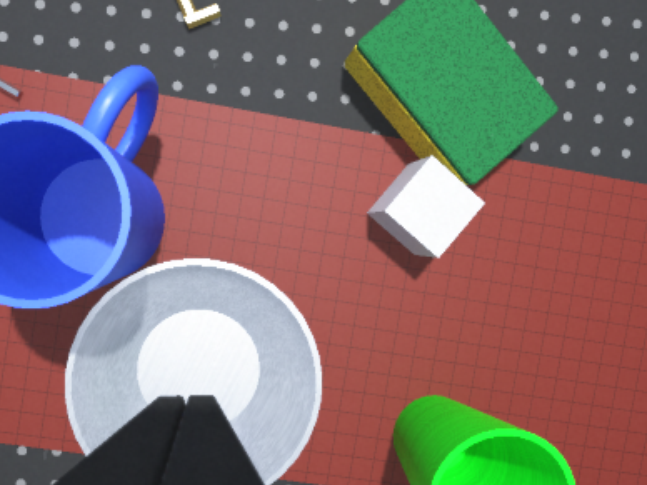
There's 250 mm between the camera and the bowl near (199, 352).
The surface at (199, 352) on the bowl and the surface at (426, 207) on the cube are 119 mm apart.
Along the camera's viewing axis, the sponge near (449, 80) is 239 mm out.
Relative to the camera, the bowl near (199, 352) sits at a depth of 250 mm.
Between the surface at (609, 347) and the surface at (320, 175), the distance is 166 mm.
